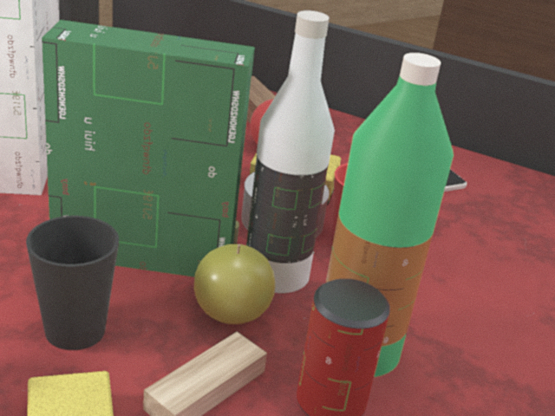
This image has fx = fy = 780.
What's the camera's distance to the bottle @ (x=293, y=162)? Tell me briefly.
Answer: Somewhere near 0.775 metres.
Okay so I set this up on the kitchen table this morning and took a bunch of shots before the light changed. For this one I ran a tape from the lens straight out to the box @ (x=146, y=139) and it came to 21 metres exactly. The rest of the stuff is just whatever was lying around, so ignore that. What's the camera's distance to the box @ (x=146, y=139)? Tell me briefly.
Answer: 21 metres can't be right. It looks like about 0.782 metres.
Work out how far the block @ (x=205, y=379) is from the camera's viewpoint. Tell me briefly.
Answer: It's 0.7 metres away.
